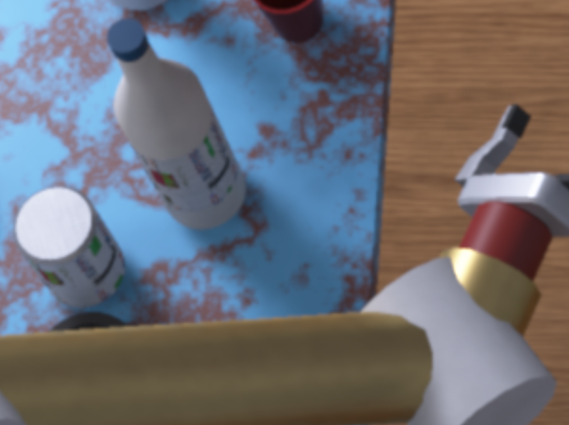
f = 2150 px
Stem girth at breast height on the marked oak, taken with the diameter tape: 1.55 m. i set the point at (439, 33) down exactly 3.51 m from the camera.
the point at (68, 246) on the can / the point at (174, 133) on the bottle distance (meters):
0.18
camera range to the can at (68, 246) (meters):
2.27
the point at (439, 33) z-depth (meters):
3.51
